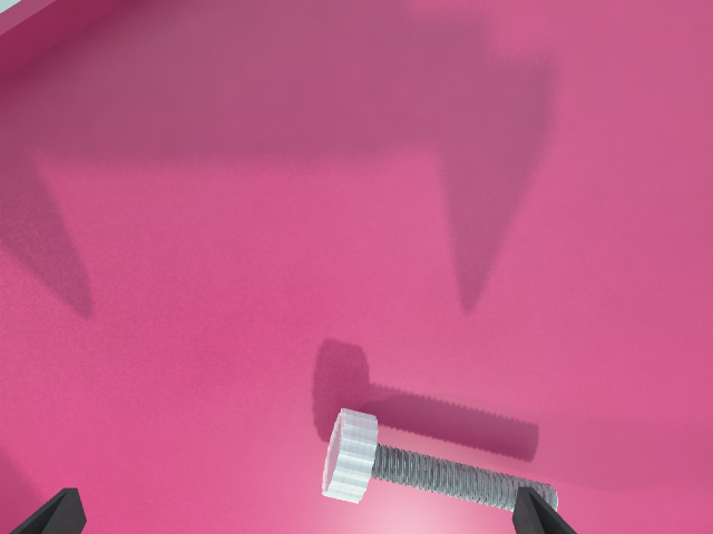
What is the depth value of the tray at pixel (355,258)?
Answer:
14.9 centimeters
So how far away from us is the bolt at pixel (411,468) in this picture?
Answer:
14.8 centimeters
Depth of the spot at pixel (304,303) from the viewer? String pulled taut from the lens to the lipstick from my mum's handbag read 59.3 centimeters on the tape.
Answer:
15.2 centimeters
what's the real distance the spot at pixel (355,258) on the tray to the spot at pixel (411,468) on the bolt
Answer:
6 centimeters
